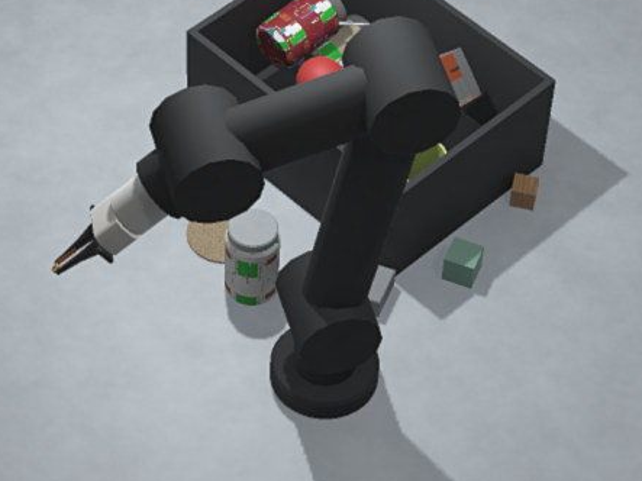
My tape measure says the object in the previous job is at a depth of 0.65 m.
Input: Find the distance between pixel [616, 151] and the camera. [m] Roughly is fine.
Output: 3.4 m.
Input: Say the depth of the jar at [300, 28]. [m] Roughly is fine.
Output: 3.3 m.
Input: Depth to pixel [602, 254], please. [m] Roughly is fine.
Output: 3.3 m.
